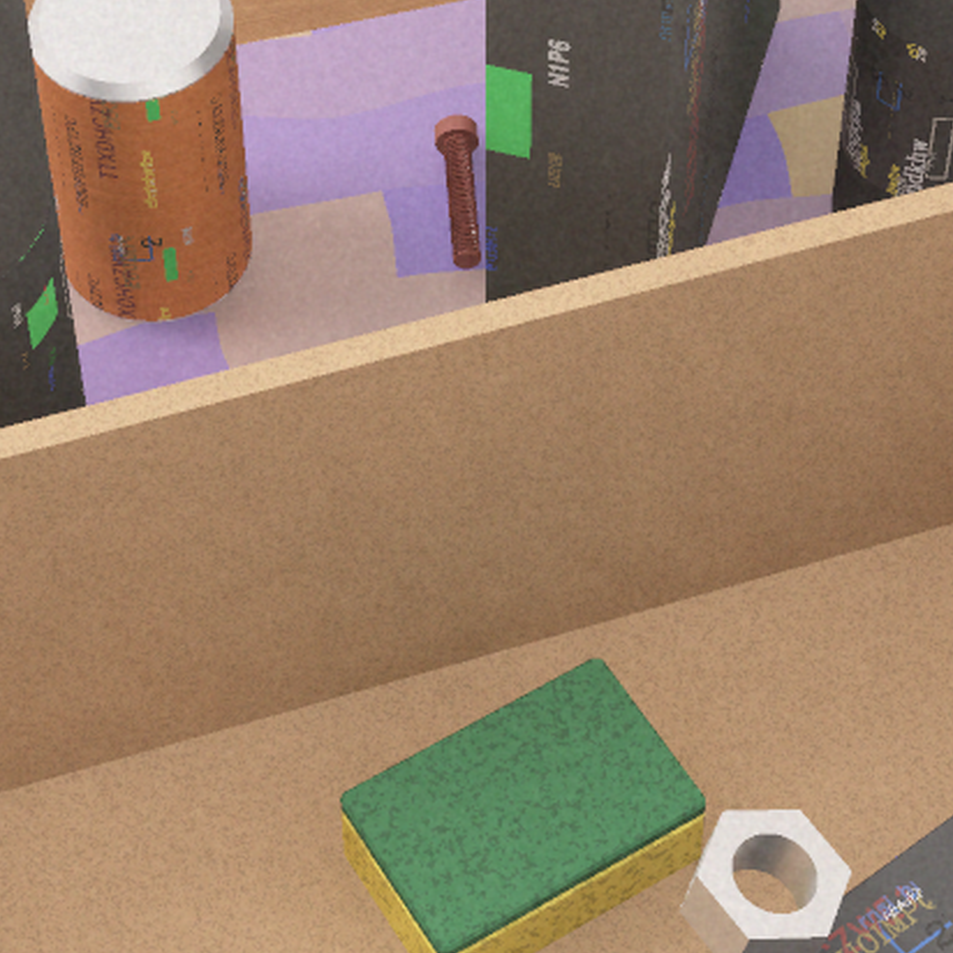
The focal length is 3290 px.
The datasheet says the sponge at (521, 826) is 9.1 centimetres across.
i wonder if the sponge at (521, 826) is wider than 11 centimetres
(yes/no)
no

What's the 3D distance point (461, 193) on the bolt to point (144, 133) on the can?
19.9 centimetres

